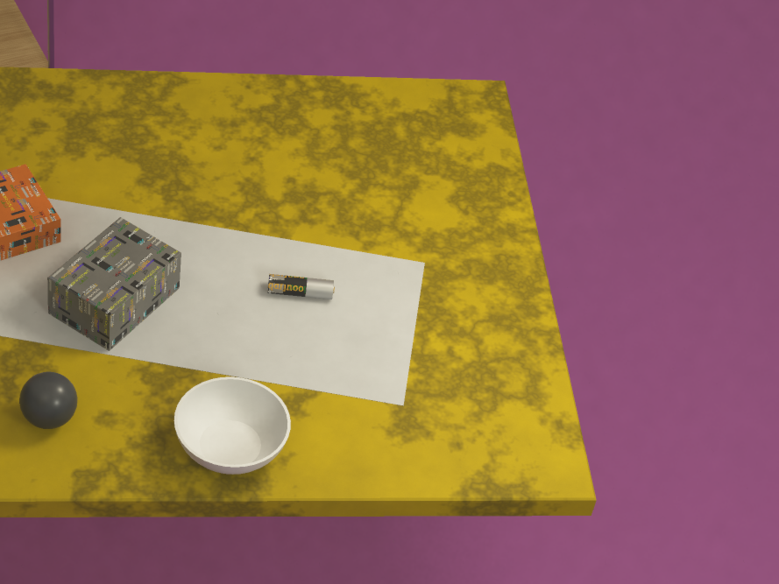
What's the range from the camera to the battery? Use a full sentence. Along the camera's viewing axis, the battery is 196 cm out.
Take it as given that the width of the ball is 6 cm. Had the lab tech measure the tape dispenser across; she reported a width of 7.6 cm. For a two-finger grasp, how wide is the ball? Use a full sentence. The span of the ball from edge to edge is 6 cm.
